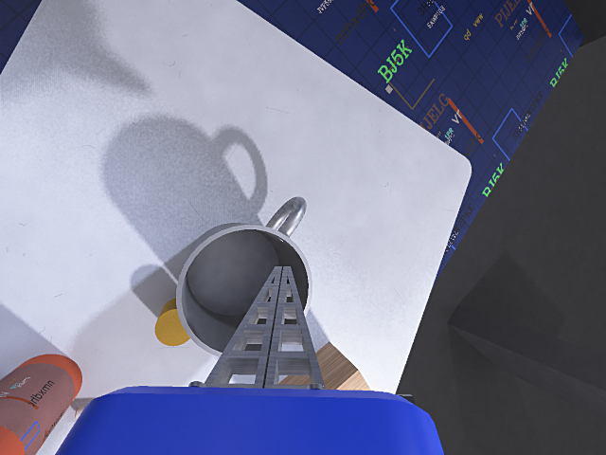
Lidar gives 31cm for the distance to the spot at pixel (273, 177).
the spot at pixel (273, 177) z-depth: 31cm
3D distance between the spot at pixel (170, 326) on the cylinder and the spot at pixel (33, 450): 10cm
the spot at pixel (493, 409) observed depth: 176cm
